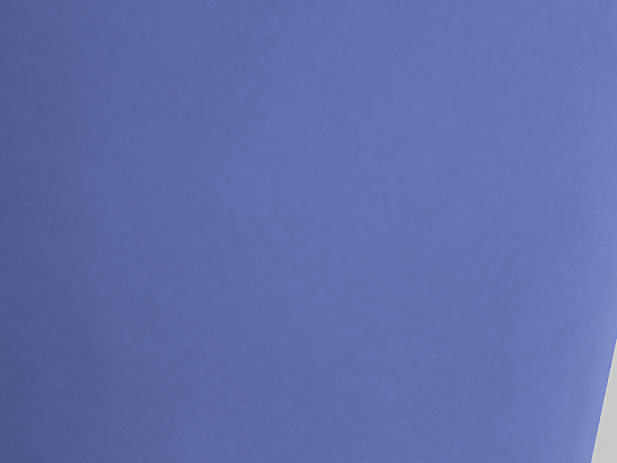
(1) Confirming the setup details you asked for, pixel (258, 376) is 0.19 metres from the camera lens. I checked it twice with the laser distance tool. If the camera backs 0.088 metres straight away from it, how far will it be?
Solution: That would be 0.278 metres.
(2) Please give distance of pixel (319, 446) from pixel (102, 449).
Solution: Straight line: 0.027 metres.
